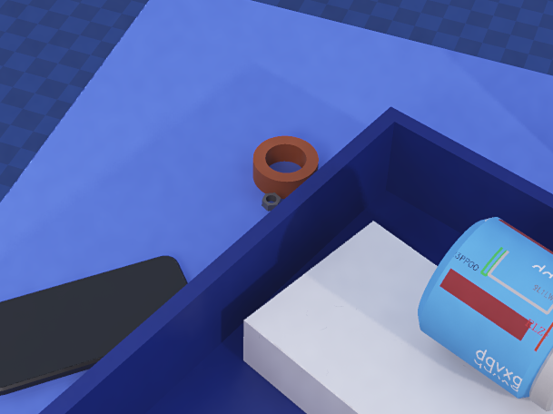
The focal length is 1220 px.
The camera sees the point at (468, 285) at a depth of 72.4 cm.
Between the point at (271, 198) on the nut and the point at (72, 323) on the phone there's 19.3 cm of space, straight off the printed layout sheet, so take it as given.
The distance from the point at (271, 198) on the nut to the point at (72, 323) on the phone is 19.3 cm.
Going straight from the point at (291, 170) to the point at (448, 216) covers 13.5 cm.
